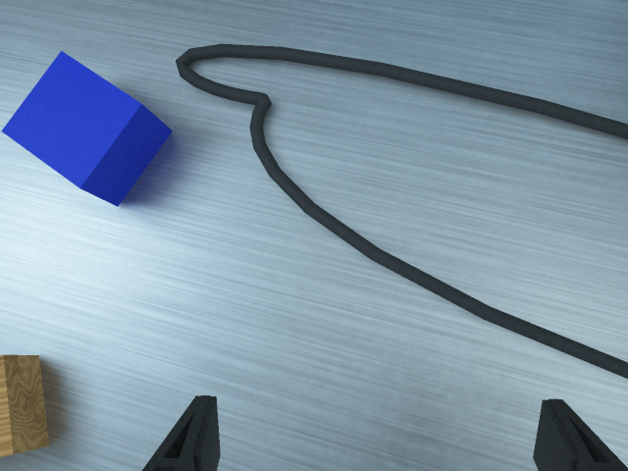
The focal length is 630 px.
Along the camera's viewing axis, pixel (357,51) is 23 cm out.
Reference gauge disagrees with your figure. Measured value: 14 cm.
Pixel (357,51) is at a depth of 14 cm.
